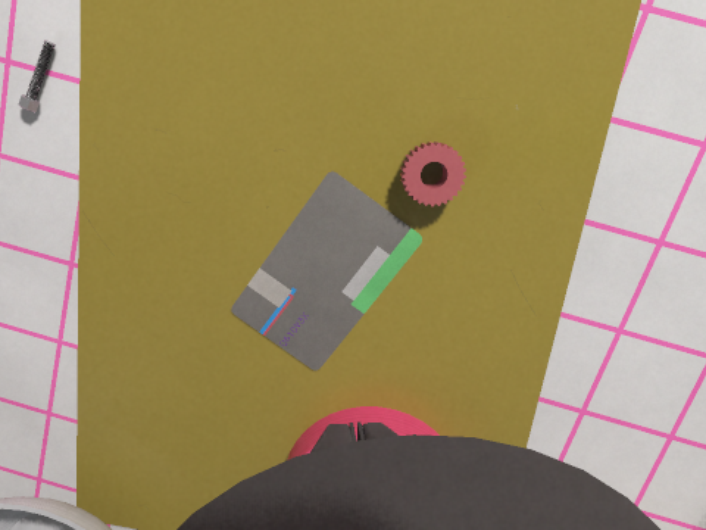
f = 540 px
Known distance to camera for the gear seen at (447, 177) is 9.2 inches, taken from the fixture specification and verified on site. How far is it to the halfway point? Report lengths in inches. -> 4.6 inches
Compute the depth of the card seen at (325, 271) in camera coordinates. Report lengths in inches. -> 10.2 inches
